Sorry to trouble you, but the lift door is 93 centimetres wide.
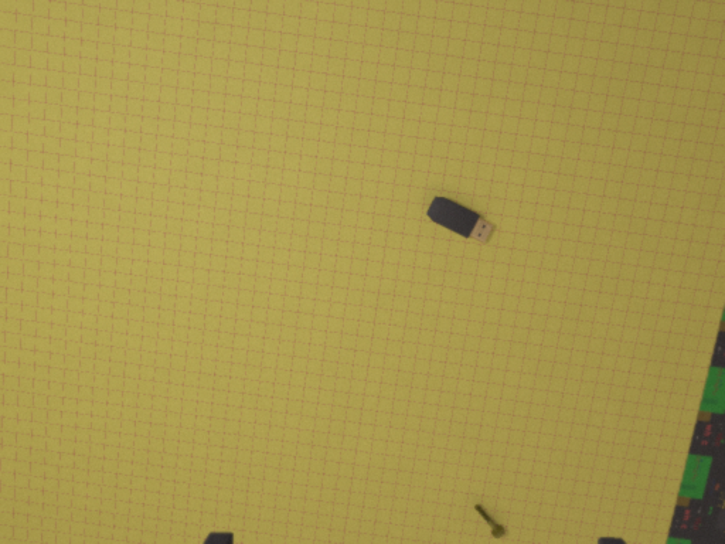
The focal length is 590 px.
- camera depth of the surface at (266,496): 42.5 centimetres
